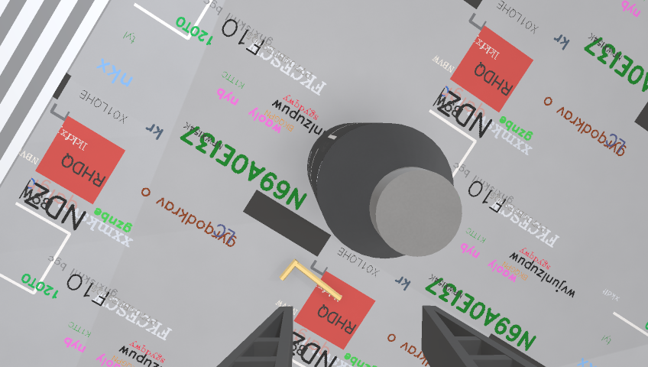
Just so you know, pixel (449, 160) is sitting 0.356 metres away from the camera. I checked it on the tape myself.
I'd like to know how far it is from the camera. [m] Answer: 0.356
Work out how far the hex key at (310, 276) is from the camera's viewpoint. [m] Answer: 0.355
